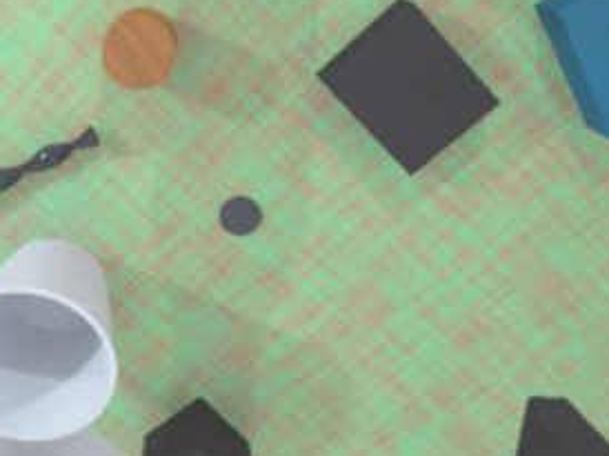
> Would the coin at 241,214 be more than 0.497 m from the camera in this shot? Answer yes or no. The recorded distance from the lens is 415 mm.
no
